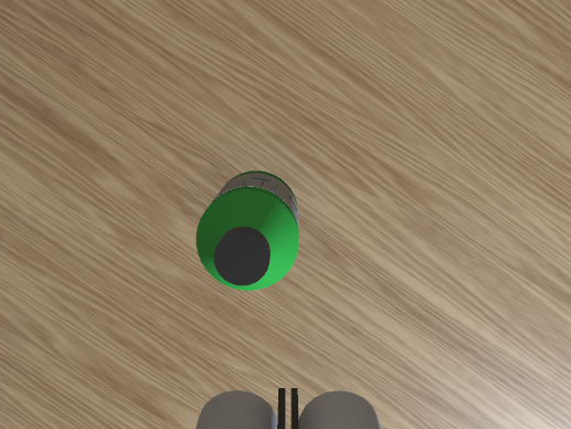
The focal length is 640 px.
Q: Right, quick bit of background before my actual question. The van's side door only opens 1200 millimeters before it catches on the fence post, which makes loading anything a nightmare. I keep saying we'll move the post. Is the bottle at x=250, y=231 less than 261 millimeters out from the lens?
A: nope
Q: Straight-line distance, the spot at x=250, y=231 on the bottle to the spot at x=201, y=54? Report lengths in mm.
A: Roughly 176 millimeters in a straight line.
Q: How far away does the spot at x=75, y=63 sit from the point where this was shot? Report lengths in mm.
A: 461 millimeters.
